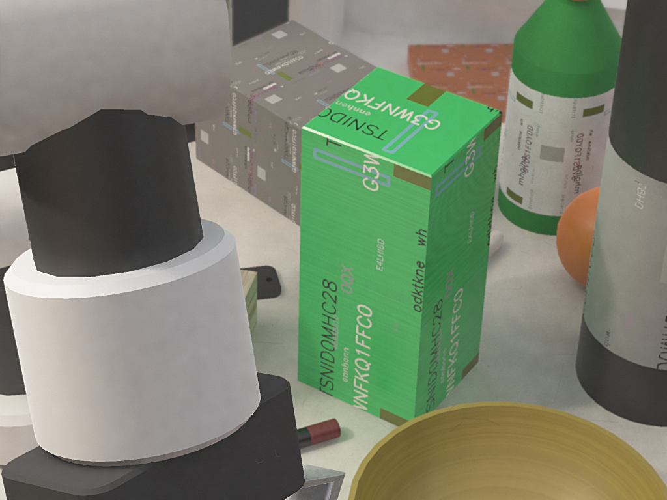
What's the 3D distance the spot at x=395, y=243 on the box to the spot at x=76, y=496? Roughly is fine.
Straight line: 0.38 m.
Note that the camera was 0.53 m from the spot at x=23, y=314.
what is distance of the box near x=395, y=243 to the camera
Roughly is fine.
0.88 m.
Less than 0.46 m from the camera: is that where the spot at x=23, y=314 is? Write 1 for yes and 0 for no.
0
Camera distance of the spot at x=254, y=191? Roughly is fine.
Depth: 1.11 m.
